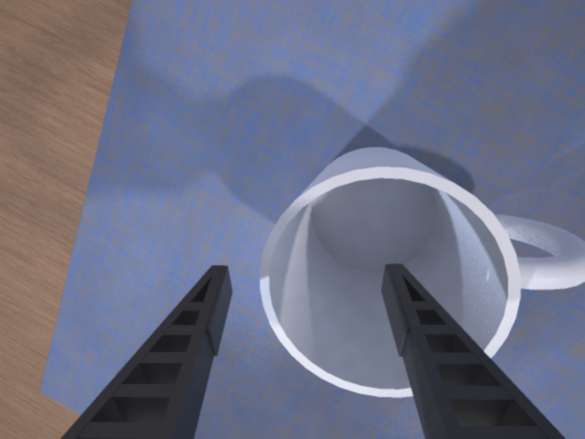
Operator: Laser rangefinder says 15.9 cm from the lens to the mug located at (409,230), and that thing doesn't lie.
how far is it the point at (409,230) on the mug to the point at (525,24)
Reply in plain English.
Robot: I get 9.4 cm.
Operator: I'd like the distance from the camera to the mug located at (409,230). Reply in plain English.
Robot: Based on your figure, 15.9 cm.
